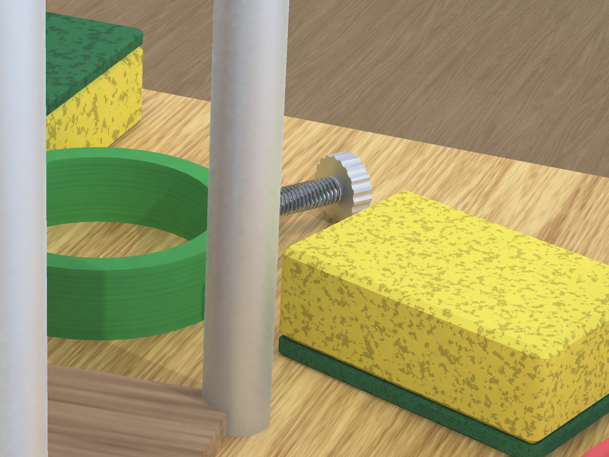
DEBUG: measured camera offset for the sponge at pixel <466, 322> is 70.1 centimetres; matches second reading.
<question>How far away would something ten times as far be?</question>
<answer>701 centimetres</answer>
